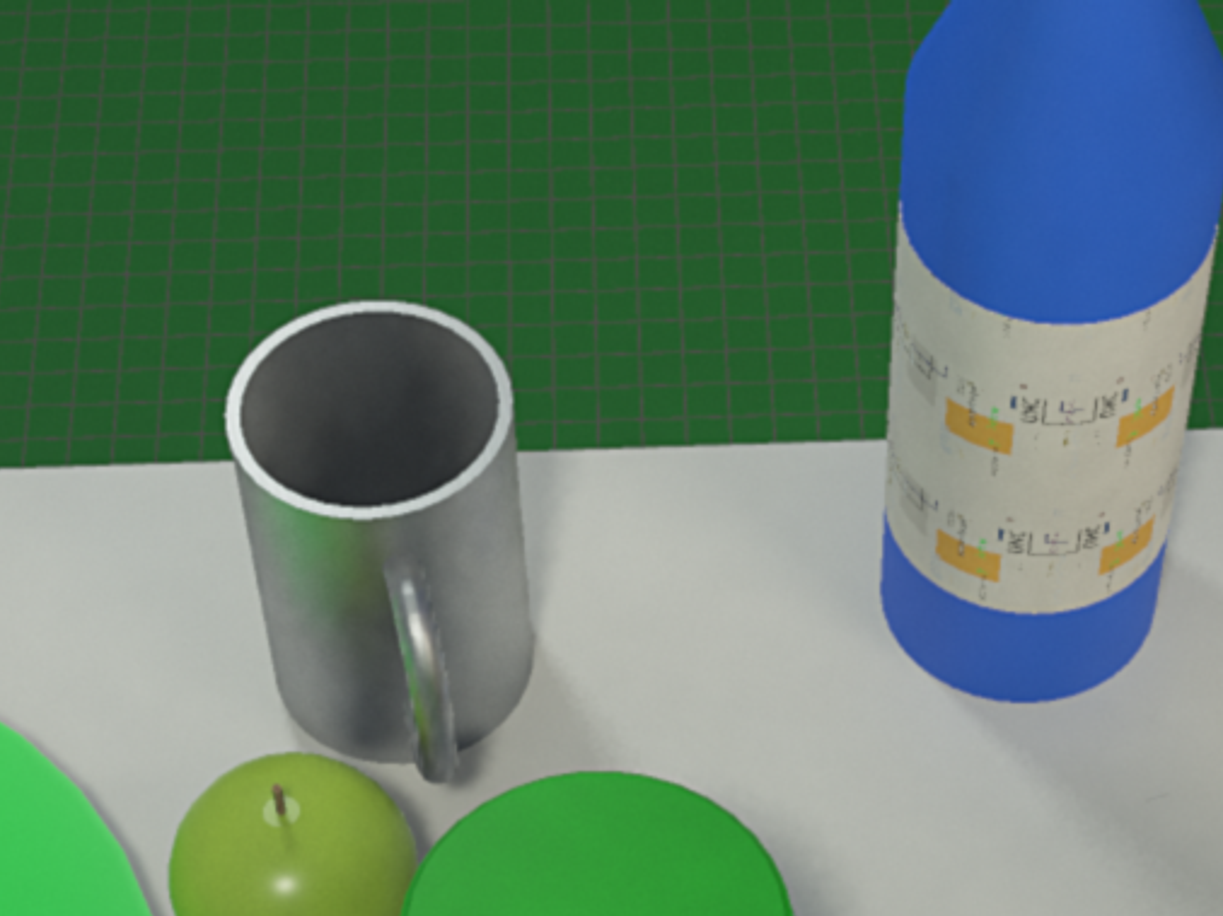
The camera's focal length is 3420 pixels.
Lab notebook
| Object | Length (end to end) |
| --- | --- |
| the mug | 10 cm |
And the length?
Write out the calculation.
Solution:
Real span ≈ 10.0 cm (your figure)
So the length is 10.0 cm.
